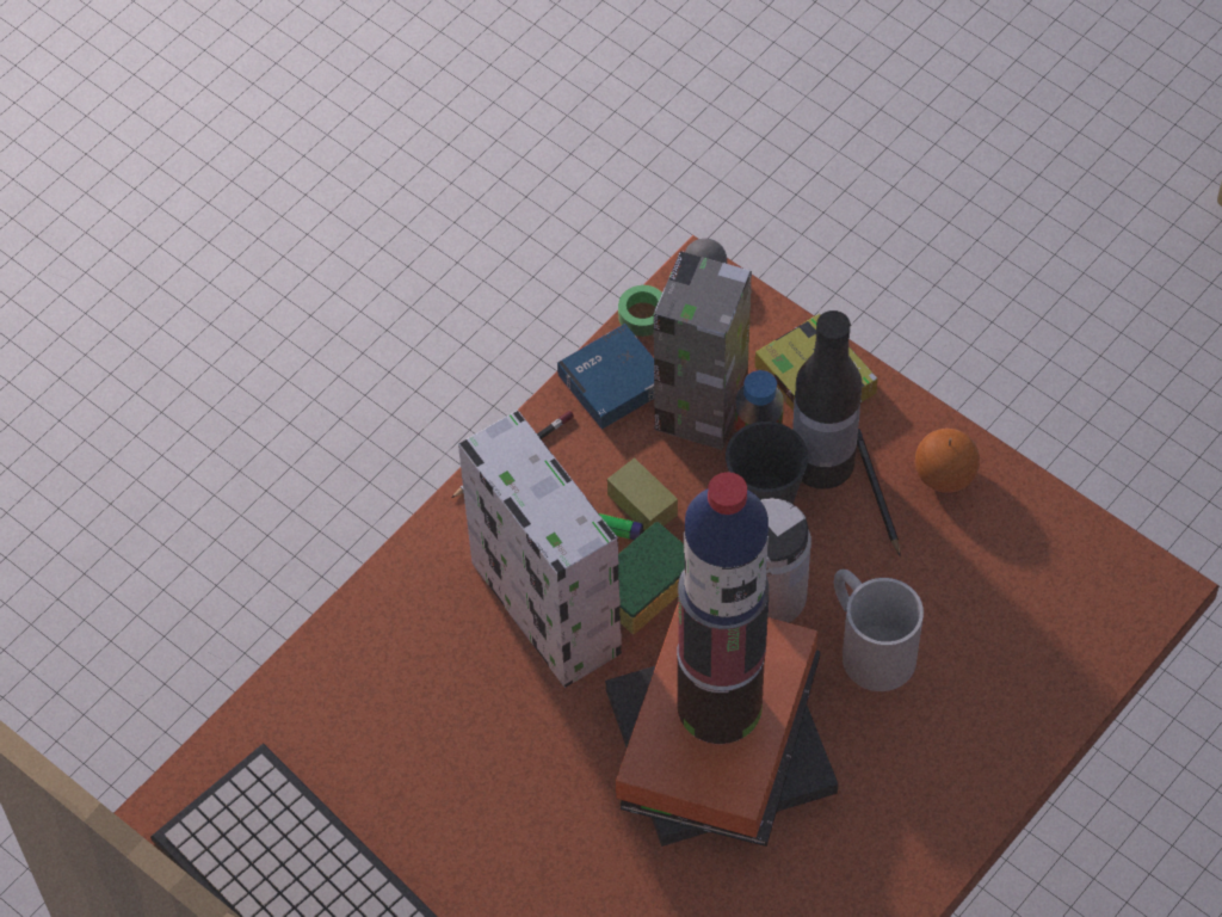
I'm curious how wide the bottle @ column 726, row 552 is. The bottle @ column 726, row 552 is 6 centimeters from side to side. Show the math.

True size = 6.0 cm (from the question)
So the width is 6.0 cm.
